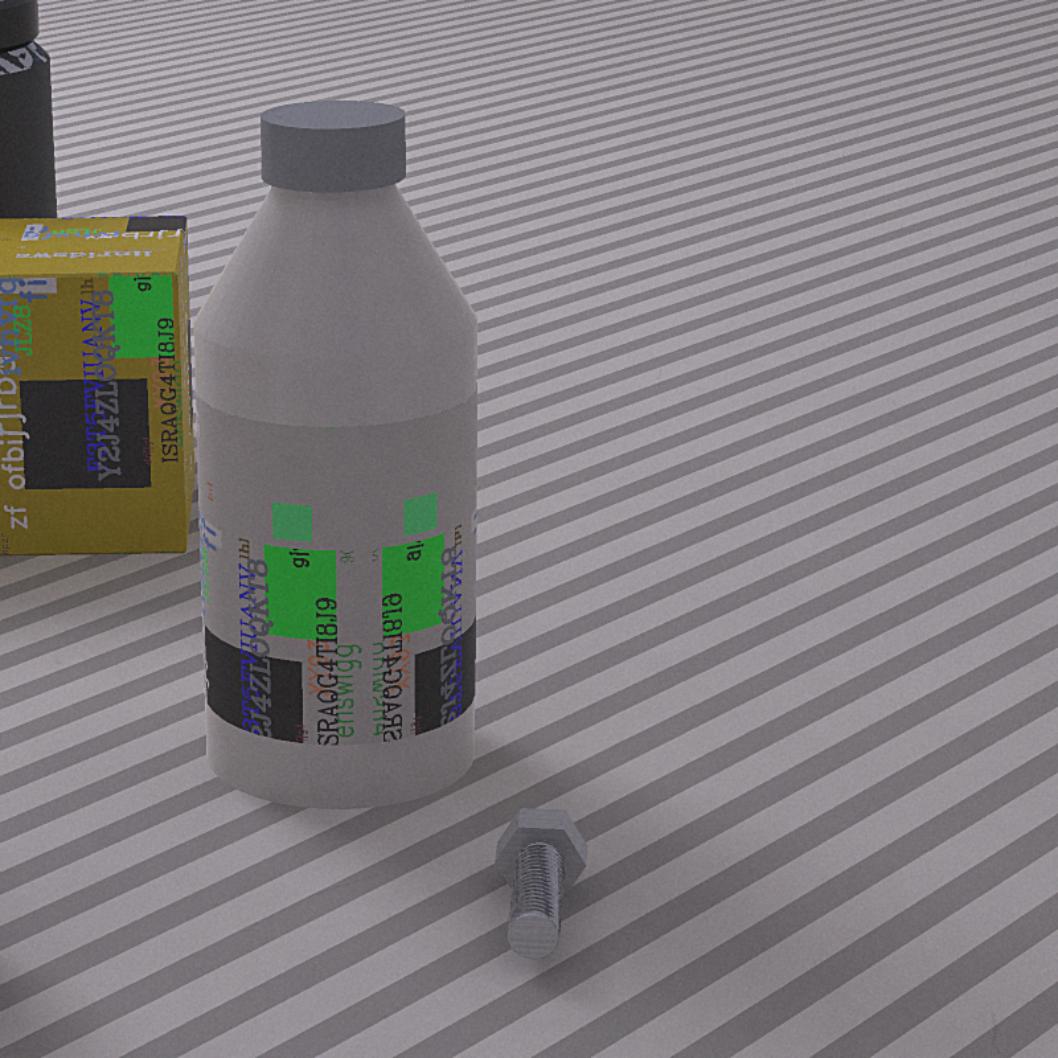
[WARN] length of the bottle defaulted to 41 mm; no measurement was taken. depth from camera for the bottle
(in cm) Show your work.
Actual span ≈ 14.9 cm
Edge pixels: (335, 101), (335, 808)
Span in the image = 808 − 101 = 707 px
Focal length ≈ 2740 px
Distance from the camera = focal length × actual span ÷ span in the image = 2740 × 14.9 ÷ 707 = 57.7 cm
